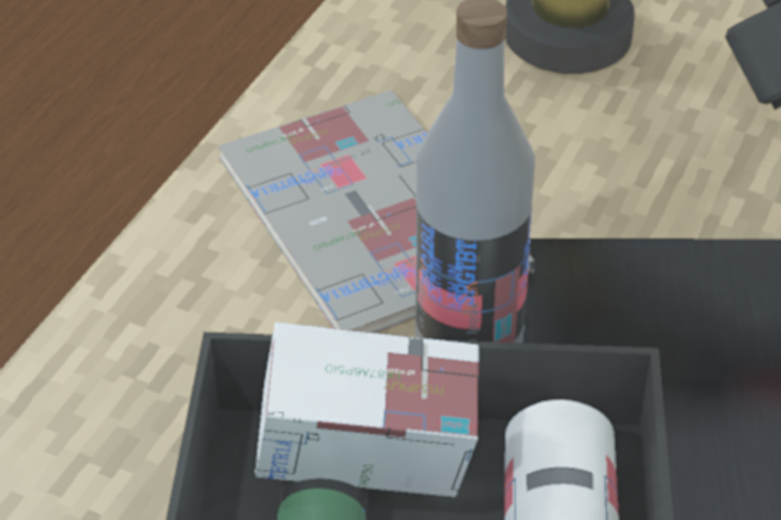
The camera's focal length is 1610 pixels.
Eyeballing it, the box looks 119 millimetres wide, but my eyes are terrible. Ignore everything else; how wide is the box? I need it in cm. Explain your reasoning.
Depth ≈ 95.2 cm
Edge pixels: (265, 399), (476, 422)
Apparent size = √((476 - 265)² + (422 - 399)²) = 212 px
Actual size = depth · apparent size / focal length = 95.2 · 212 / 1610 = 12.5 cm
